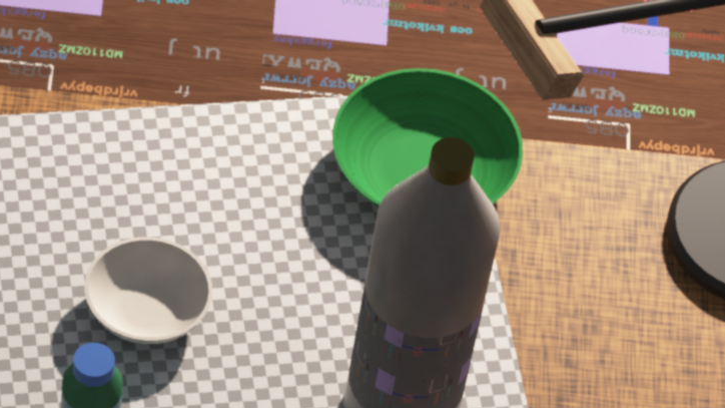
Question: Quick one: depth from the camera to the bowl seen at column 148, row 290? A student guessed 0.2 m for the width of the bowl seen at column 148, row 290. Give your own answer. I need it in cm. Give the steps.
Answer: True span ≈ 9.6 cm
Edges: (85, 290), (211, 290)
Span in pixels = 211 − 85 = 126 px
Focal length ≈ 3370 px
Depth = focal length × true span / span in pixels = 3370 × 9.6 / 126 = 256.8 cm
